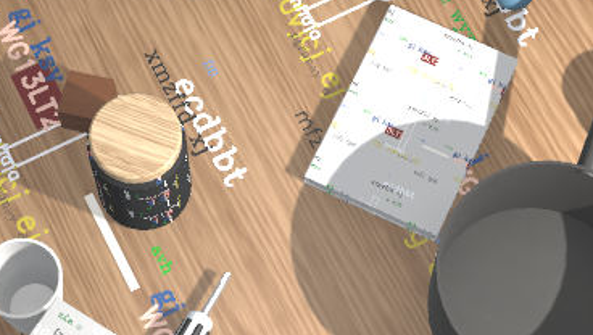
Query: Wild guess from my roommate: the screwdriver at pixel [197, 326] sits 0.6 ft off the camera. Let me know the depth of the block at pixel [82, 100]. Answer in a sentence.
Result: Relative to the camera, the block at pixel [82, 100] sits at a depth of 5.2 ft.
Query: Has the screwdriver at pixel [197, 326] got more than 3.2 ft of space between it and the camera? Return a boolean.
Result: true
